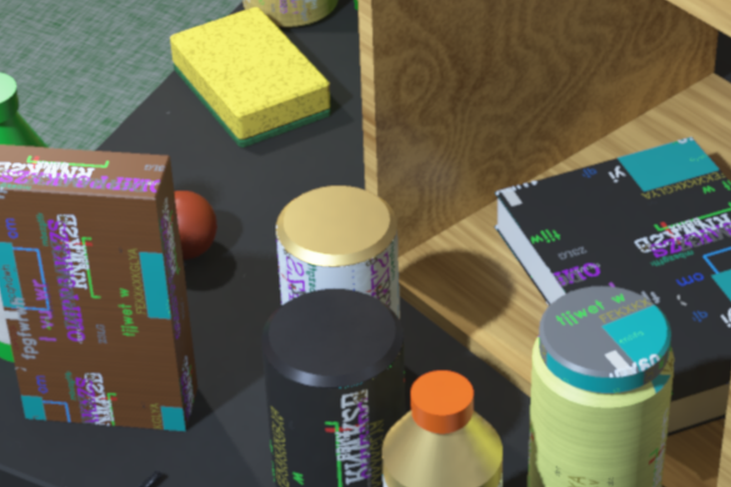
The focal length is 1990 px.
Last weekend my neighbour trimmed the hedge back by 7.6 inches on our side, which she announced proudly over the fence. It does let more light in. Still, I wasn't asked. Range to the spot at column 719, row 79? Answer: That's 53.2 inches.
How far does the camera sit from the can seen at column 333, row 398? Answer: Around 39.9 inches.
